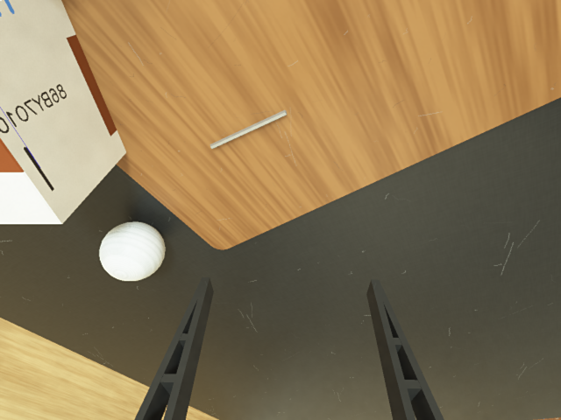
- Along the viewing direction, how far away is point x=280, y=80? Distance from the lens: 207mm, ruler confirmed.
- 207mm
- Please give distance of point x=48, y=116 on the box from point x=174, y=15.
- 98mm
